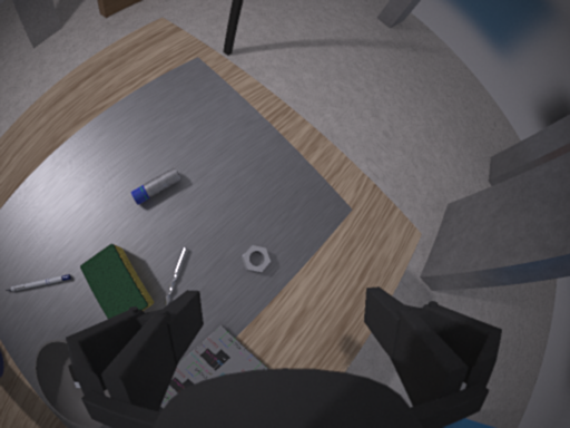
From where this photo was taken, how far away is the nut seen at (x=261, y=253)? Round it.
33 centimeters
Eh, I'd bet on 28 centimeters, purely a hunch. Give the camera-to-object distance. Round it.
33 centimeters
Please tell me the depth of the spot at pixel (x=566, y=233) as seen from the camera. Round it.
53 centimeters
